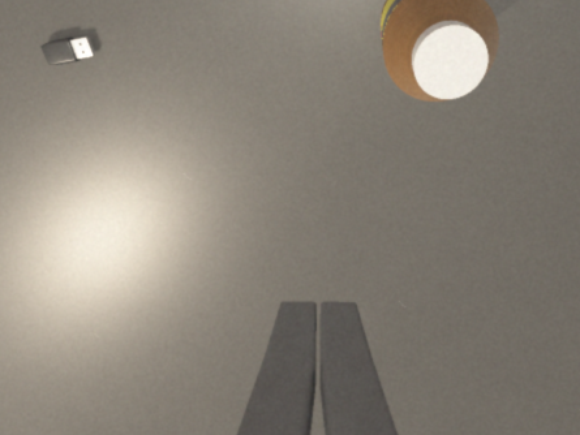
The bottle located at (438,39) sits 20.1cm from the camera.
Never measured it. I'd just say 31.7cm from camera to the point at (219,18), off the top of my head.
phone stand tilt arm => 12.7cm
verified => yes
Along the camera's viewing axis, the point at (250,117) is 35.9cm out.
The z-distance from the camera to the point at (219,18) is 32.8cm.
